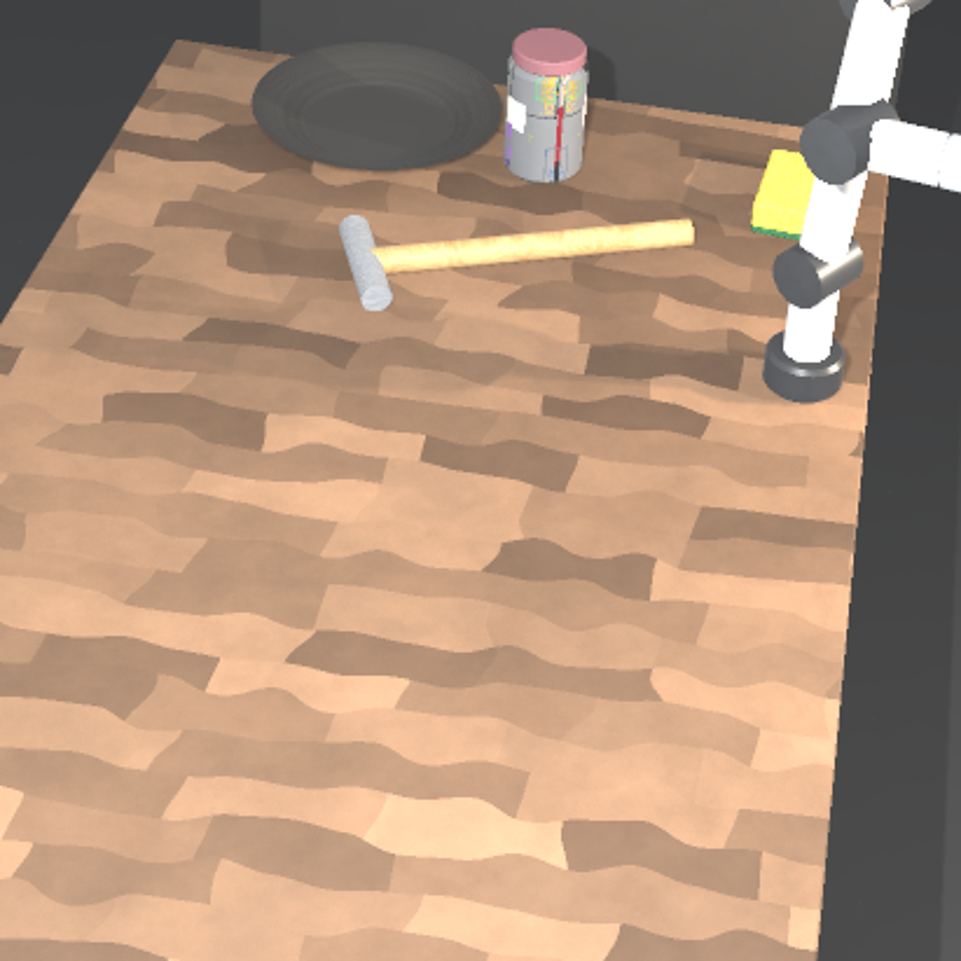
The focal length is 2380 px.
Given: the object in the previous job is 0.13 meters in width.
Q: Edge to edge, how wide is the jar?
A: around 0.07 meters
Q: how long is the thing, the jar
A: around 0.14 meters
